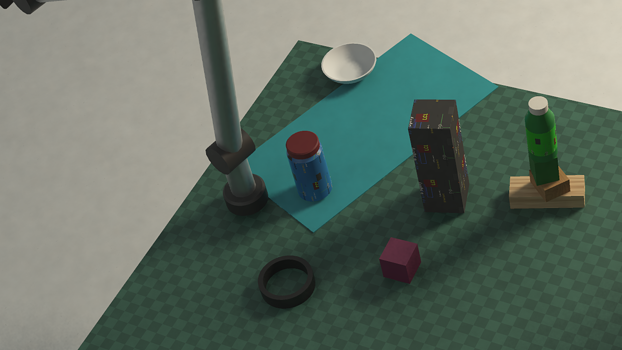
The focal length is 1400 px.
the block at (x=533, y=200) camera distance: 2.33 m.
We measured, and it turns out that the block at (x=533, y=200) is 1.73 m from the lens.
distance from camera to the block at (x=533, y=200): 1.73 m.
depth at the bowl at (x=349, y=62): 1.98 m.
